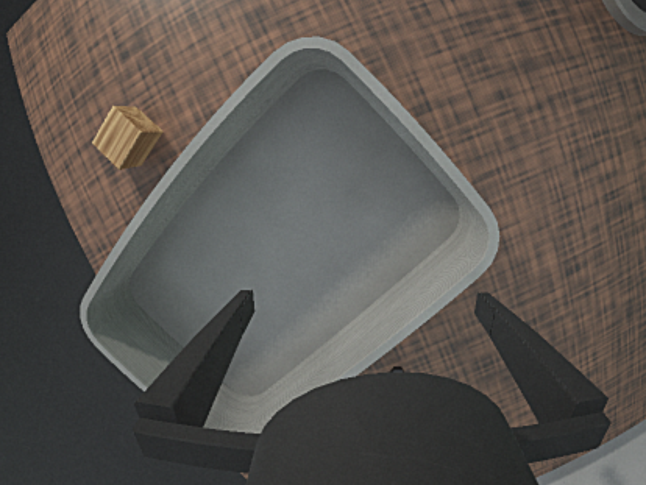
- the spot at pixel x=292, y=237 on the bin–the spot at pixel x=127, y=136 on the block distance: 16 centimetres.
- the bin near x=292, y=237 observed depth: 30.8 centimetres.
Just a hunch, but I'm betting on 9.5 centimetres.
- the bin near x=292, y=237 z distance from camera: 30.8 centimetres.
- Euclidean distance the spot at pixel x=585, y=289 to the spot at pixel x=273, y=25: 37.2 centimetres.
